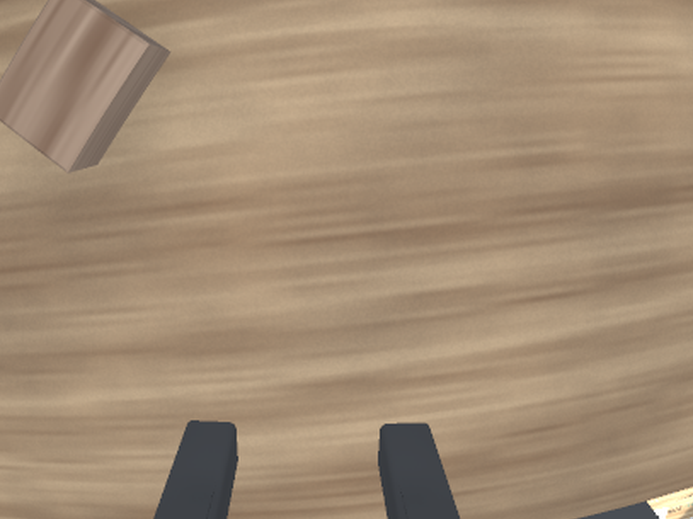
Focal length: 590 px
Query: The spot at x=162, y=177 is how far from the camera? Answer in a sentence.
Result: It's roughly 0.144m from the lens.
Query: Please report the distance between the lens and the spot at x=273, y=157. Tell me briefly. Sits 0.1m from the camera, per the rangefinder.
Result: 0.1m from the camera.
